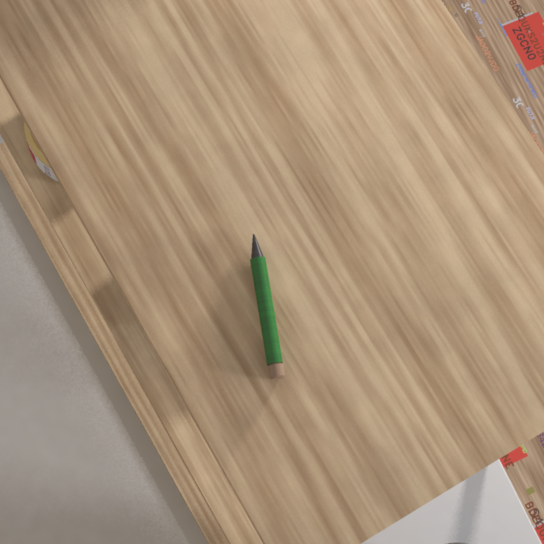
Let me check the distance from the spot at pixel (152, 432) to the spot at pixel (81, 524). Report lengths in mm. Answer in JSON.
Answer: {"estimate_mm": 102}
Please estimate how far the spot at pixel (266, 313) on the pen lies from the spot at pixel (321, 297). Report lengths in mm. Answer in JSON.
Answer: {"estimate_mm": 36}
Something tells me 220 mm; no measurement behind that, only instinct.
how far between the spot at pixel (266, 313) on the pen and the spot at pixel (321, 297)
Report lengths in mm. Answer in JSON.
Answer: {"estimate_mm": 36}
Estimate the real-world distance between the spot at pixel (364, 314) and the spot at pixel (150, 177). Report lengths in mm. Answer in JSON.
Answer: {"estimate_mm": 150}
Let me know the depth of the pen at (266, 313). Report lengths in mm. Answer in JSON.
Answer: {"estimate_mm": 707}
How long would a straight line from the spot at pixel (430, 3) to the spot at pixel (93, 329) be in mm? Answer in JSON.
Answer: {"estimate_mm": 508}
